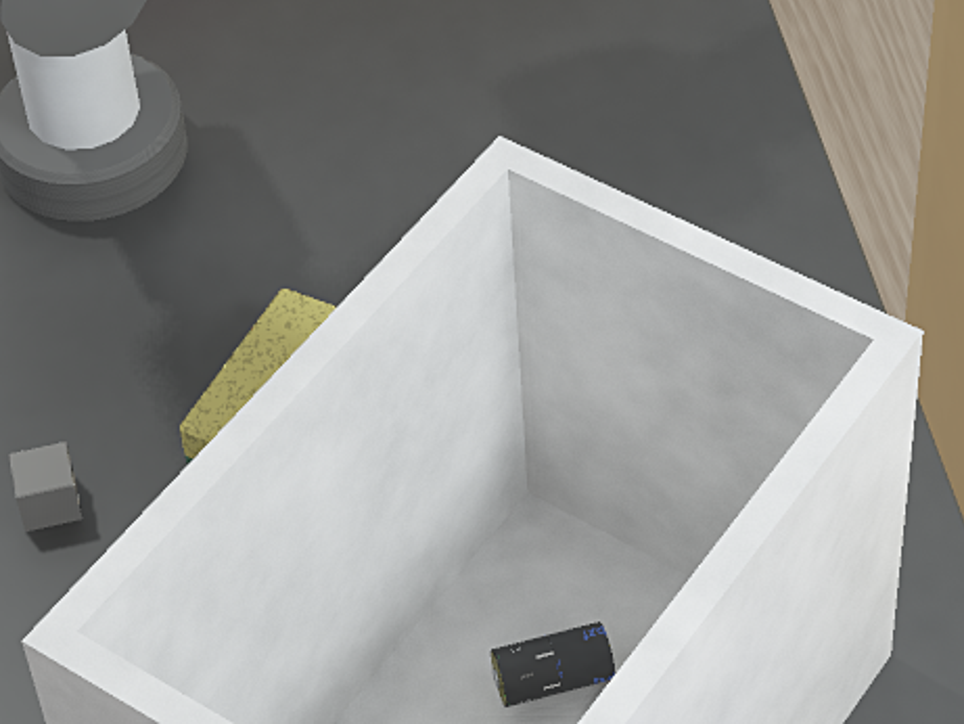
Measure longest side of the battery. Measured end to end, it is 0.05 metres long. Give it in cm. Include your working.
Actual size ≈ 5.0 cm (your figure)
So the length is 5.0 cm.
